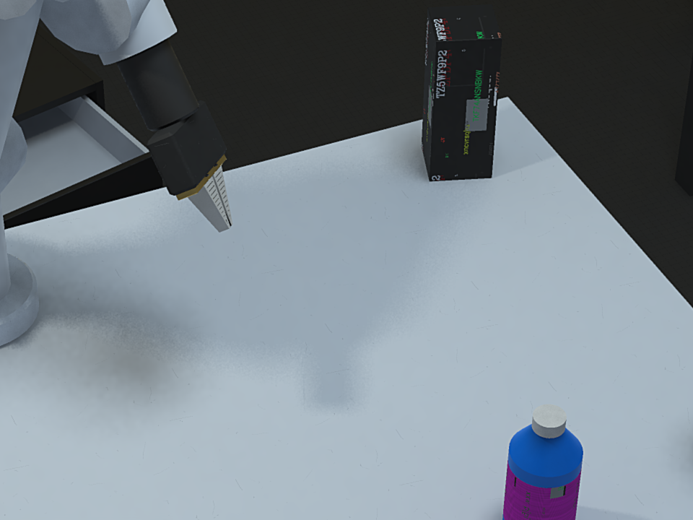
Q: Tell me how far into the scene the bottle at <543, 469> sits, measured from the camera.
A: Approx. 1.88m.
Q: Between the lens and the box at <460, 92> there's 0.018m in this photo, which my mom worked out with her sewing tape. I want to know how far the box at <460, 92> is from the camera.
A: It looks closer to 2.29m, so I'd double-check that 0.018m.
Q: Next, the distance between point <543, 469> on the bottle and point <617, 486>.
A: Approx. 0.16m.
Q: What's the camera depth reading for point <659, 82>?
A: Approx. 3.97m.
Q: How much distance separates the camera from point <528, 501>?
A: Approx. 1.91m.
